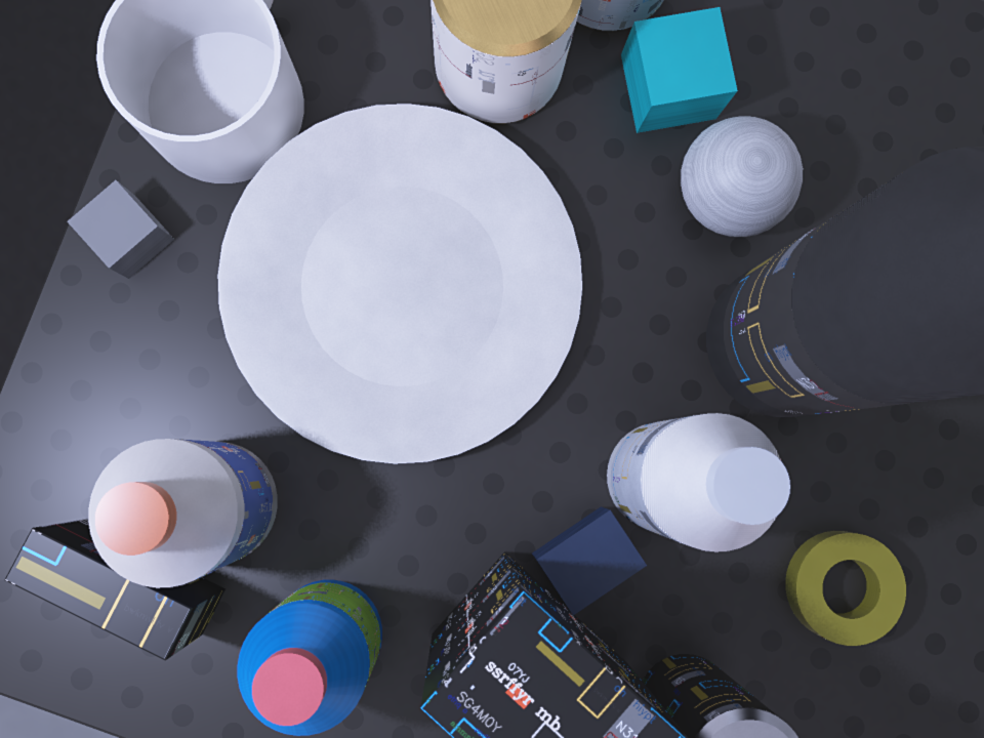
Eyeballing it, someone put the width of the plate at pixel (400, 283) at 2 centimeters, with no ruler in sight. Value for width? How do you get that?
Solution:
Distance ≈ 57.8 cm
Edge pixels: (238, 202), (560, 364)
Apparent size = √((560 − 238)² + (364 − 202)²) = 360 px
Focal length ≈ 1050 px
Actual size = distance × apparent size ÷ focal length = 57.8 × 360 ÷ 1050 = 19.8 cm
